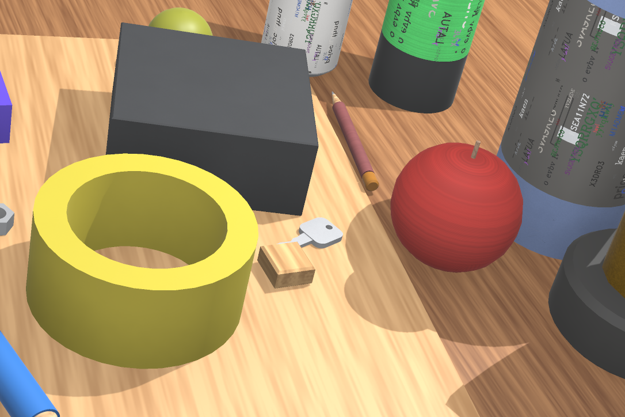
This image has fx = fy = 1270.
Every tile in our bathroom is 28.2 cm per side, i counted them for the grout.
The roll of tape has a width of 10.2 cm.
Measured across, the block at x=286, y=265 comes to 2.5 cm.
